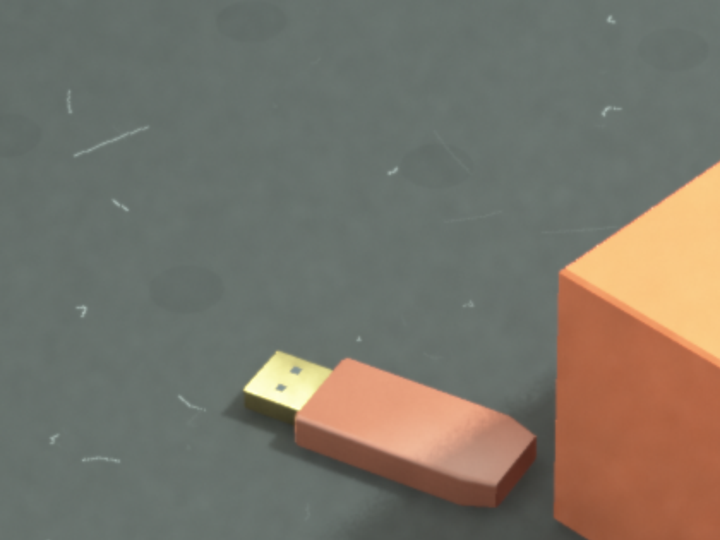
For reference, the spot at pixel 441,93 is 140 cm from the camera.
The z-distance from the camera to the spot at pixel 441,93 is 140 cm.
